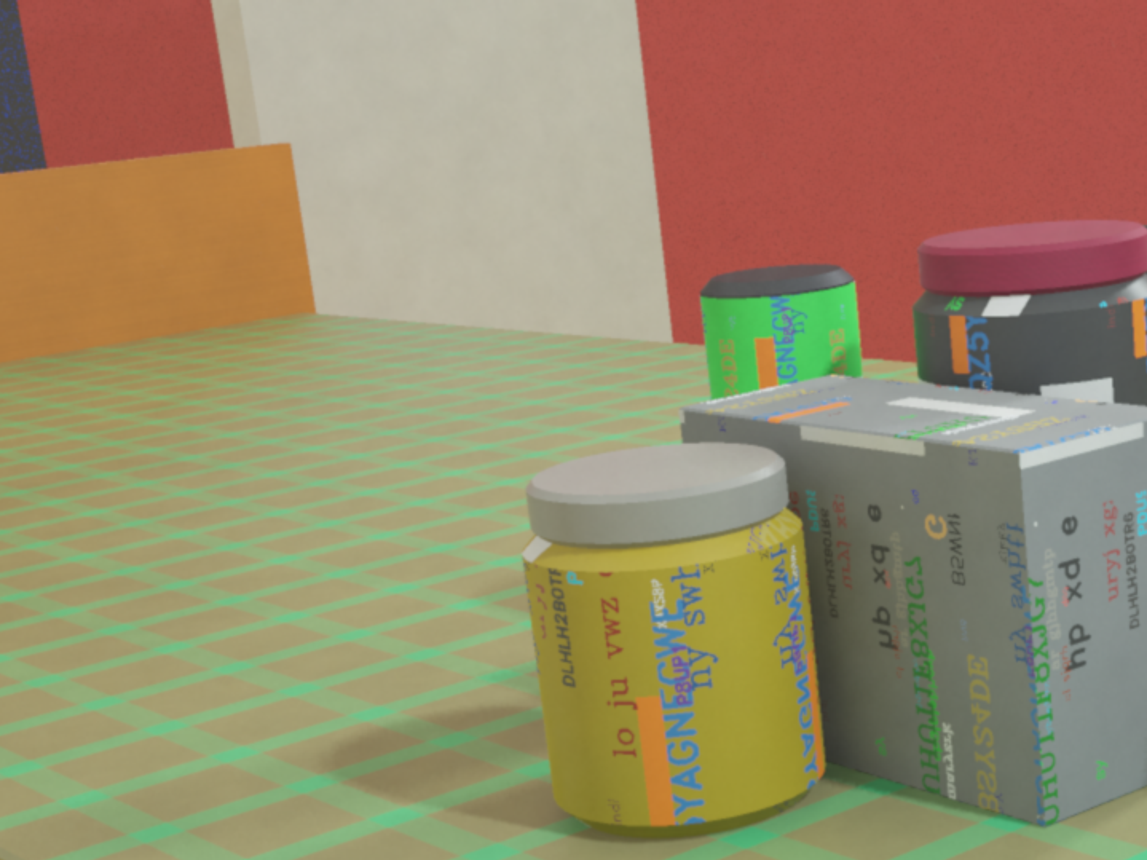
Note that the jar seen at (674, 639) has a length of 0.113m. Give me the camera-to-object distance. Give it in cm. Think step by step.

True size = 11.3 cm (your figure)
Edge pixels: (650, 448), (698, 836)
Size in the image = sqrt((698 - 650)^2 + (836 - 448)^2) = 391 px
Focal length ≈ 2270 px
Depth = focal length * true size / size in the image = 2270 * 11.3 / 391 = 65.6 cm
